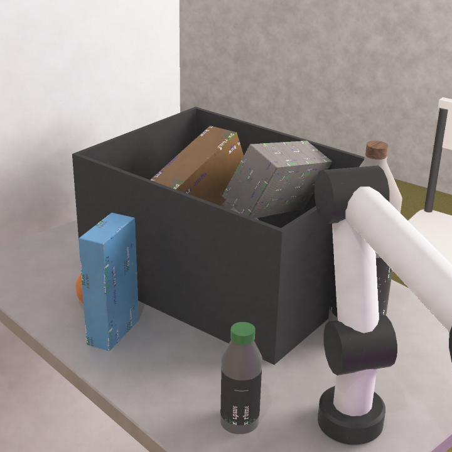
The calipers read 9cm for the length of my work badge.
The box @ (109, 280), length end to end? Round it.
19cm
